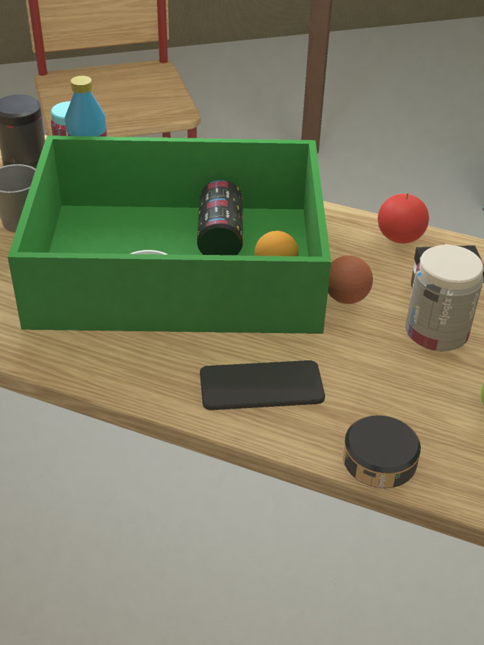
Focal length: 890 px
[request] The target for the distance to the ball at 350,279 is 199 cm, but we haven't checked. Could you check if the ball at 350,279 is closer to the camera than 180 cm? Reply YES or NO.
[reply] YES.
